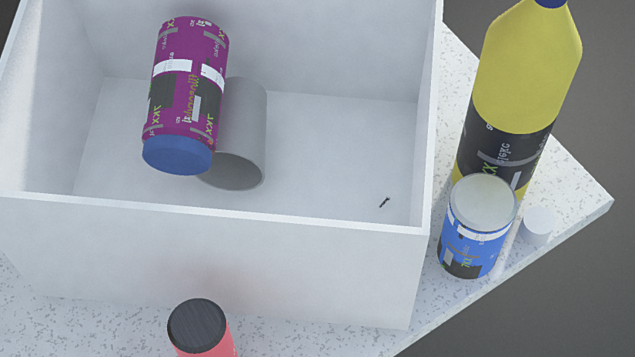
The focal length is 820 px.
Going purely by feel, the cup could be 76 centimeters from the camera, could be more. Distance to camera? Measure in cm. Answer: I'd say 88.1 centimeters.
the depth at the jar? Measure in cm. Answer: About 81.7 centimeters.
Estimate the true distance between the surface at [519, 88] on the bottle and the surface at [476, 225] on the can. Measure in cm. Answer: 13.6 centimeters
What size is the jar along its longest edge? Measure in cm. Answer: It's 16.3 centimeters long.
